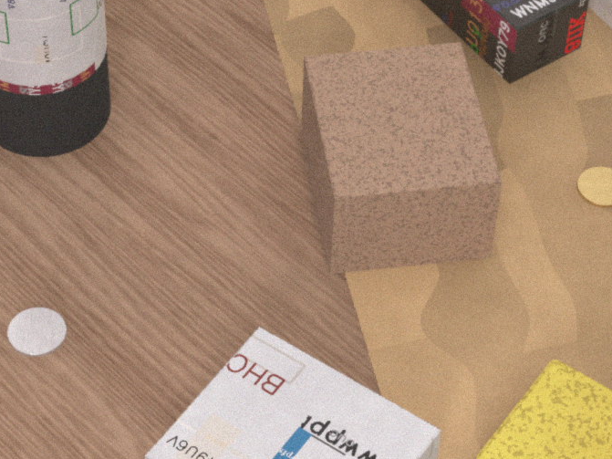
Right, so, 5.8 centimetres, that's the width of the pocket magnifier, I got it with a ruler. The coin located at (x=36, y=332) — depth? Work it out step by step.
Physical size ≈ 2.4 cm
Edge pixels: (7, 332), (66, 332)
Size in the image = 66 − 7 = 59 px
Focal length ≈ 1930 px
Depth = focal length × physical size / size in the image = 1930 × 2.4 / 59 = 78.5 cm
